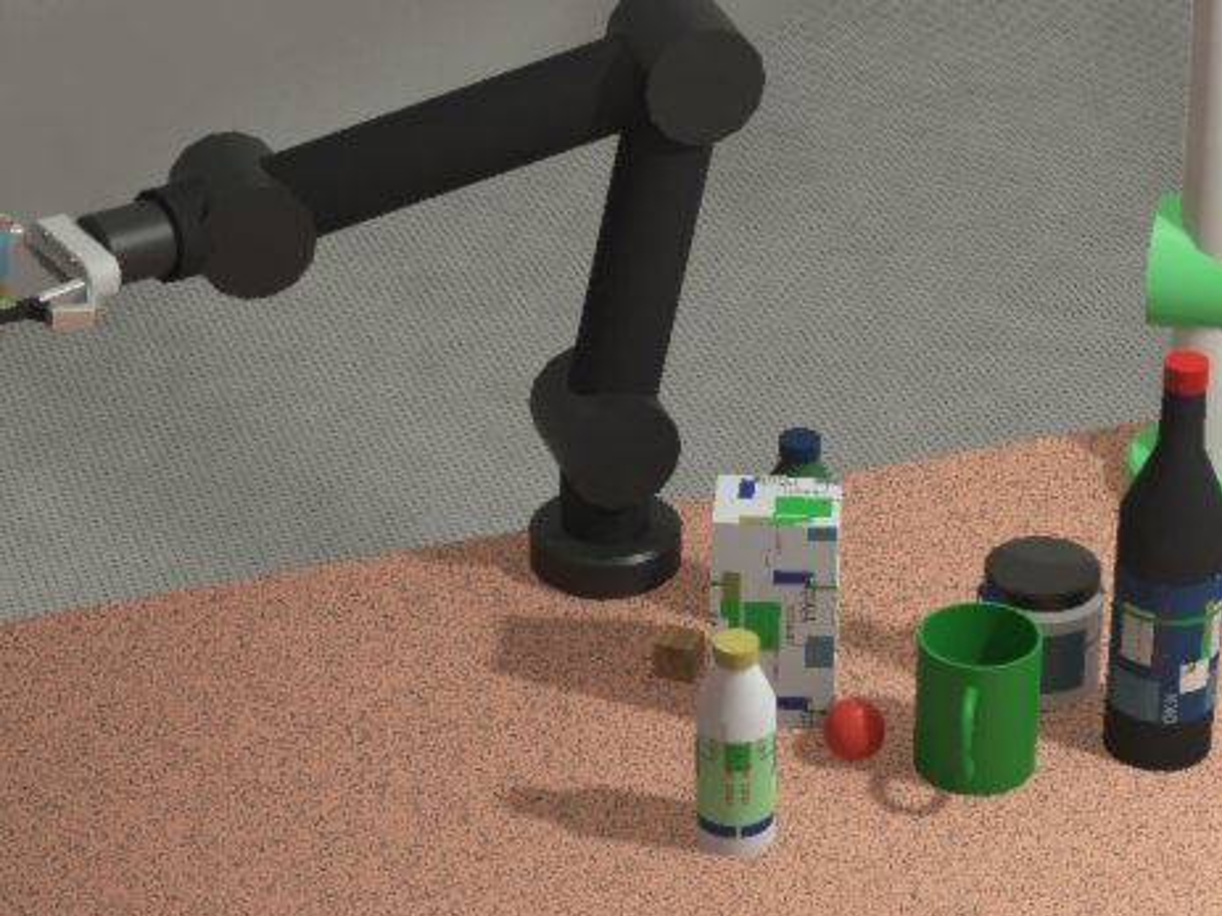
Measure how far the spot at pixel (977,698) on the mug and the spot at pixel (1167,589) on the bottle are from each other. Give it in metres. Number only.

0.15

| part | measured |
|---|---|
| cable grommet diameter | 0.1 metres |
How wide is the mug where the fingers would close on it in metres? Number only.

0.08

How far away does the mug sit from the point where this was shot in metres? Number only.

2.62

